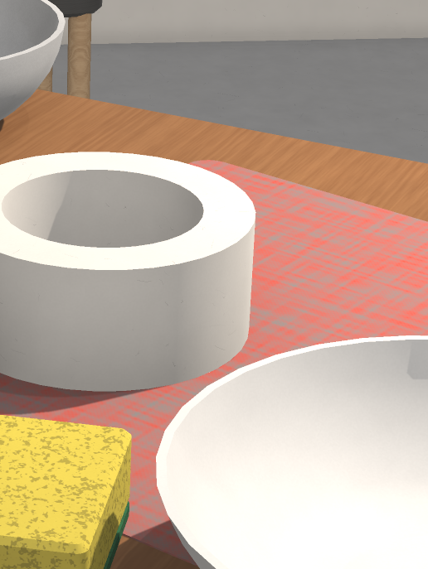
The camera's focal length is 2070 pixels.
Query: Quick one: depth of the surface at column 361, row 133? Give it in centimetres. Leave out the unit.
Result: 338.6
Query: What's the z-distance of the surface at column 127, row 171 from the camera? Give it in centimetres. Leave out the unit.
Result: 80.9
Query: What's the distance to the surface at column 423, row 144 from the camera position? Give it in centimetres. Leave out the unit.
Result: 335.3
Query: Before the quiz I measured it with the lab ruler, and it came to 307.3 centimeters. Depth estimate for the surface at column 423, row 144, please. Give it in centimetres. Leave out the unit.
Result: 307.3
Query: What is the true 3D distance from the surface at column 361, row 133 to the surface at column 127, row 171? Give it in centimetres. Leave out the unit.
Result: 238.2
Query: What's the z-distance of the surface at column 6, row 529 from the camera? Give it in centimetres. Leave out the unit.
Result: 54.5
